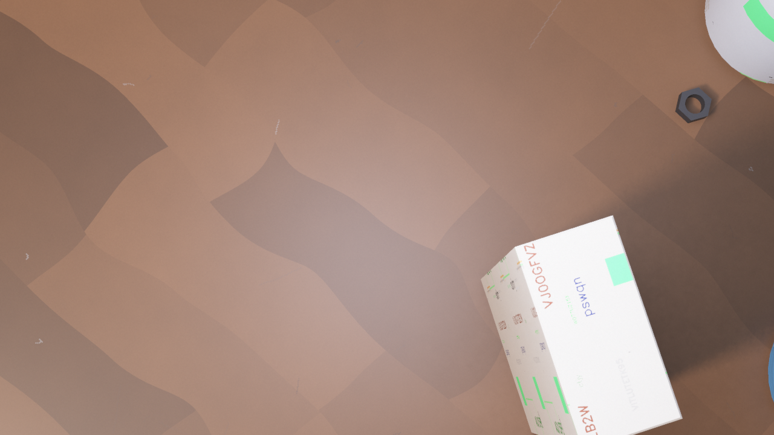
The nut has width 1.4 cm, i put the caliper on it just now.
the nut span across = 1.4 cm.
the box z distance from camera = 42.9 cm.
